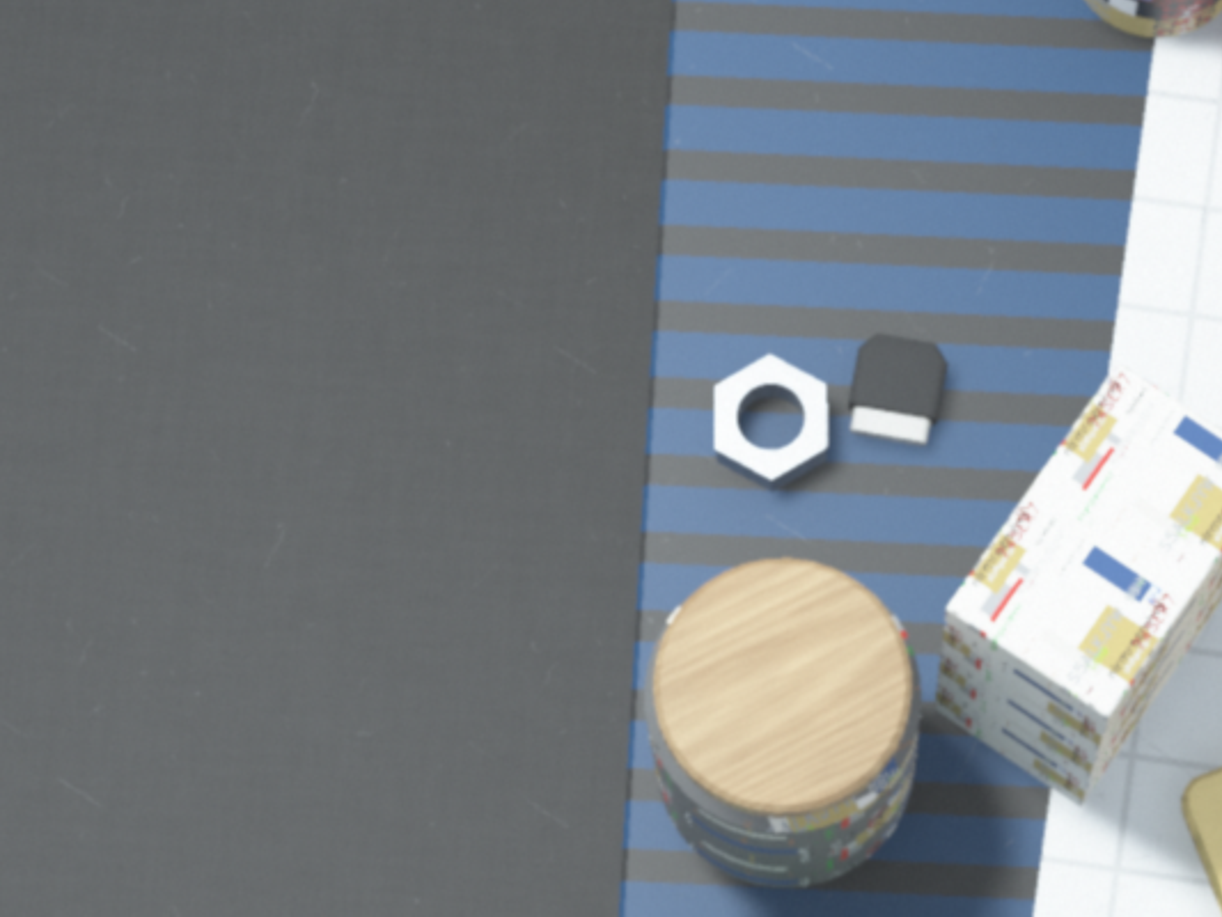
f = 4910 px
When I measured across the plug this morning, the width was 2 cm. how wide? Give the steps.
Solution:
True size ≈ 2.0 cm (your figure)
So the width is 2.0 cm.
